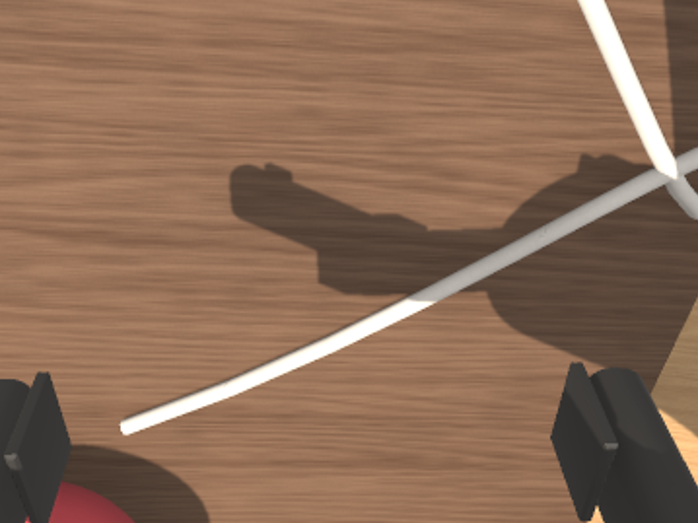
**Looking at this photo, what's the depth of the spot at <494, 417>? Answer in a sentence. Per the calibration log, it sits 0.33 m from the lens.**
It's 0.33 m away.

